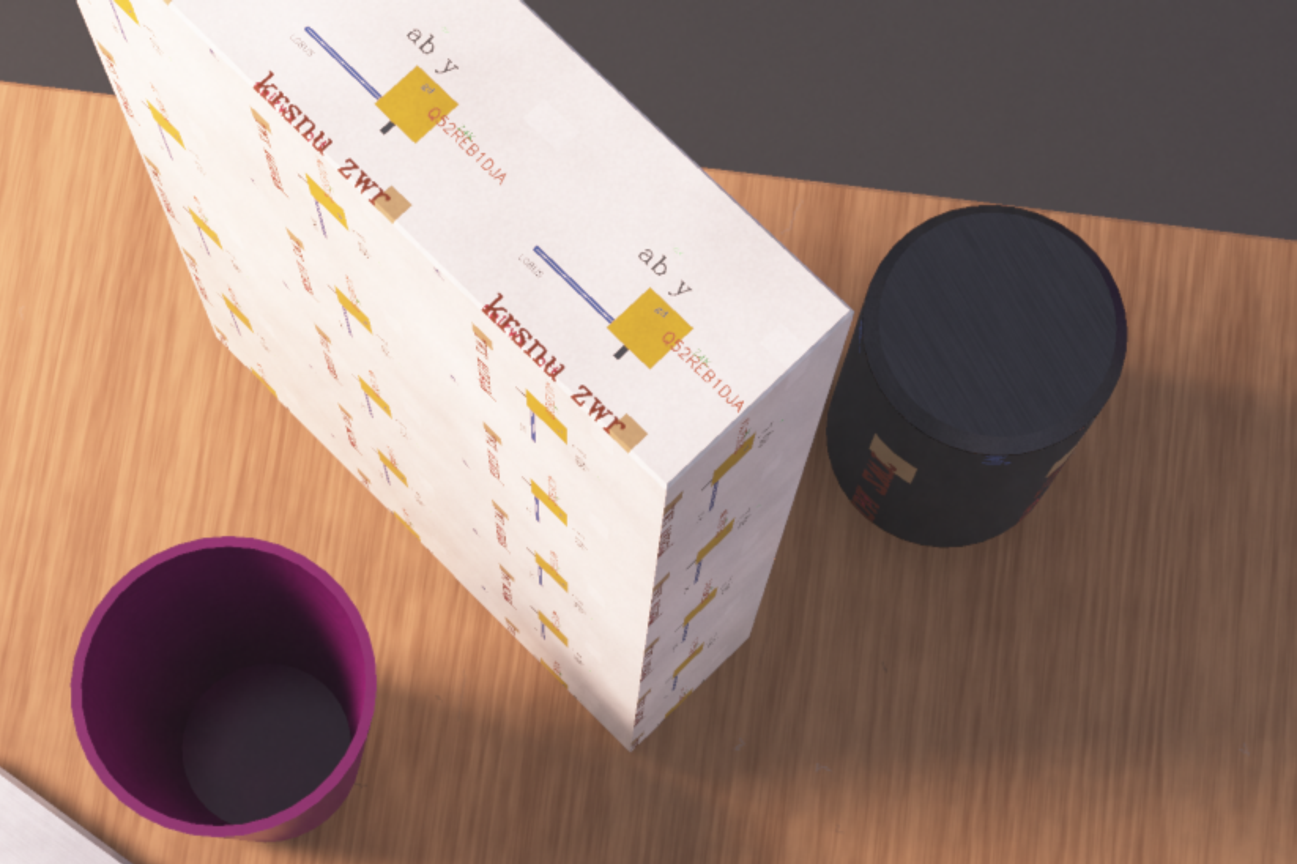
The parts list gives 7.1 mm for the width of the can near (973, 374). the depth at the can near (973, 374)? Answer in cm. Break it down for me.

7.1 mm can't be right, so I'll go by the picture.
Real size ≈ 7.1 cm
Edges: (863, 304), (1076, 446)
Size in the image = √((1076 − 863)² + (446 − 304)²) = 256 px
Focal length ≈ 2470 px
Distance from the camera = focal length × real size ÷ size in the image = 2470 × 7.1 ÷ 256 = 68.5 cm
